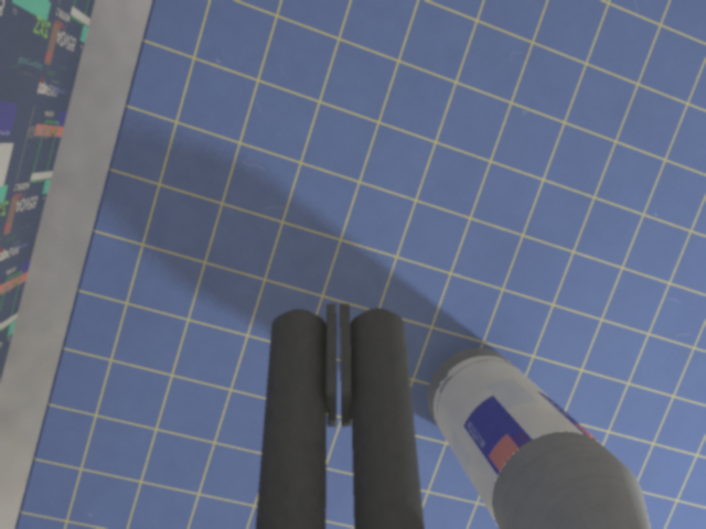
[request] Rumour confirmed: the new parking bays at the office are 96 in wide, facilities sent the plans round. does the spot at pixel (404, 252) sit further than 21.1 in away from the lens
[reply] no
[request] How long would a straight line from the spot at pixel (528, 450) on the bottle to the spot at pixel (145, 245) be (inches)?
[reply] 9.2 in
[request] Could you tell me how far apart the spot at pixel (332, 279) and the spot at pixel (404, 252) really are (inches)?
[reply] 1.8 in
